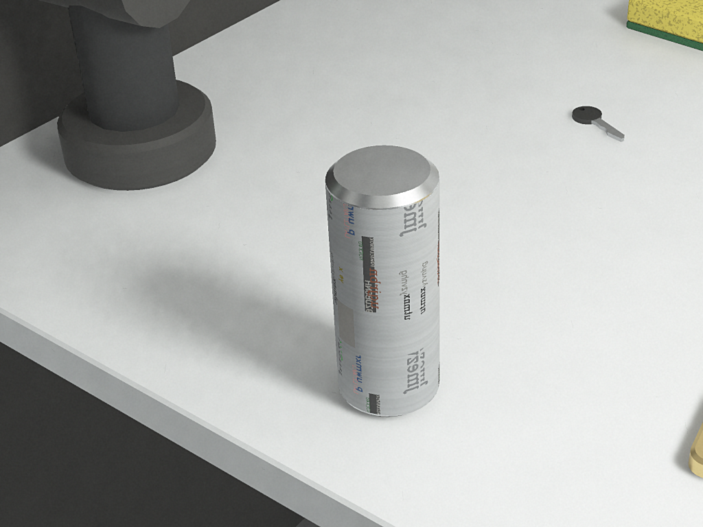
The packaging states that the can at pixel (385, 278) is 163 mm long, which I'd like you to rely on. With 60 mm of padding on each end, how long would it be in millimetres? 283
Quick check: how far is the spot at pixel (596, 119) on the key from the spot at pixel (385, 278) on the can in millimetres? 410
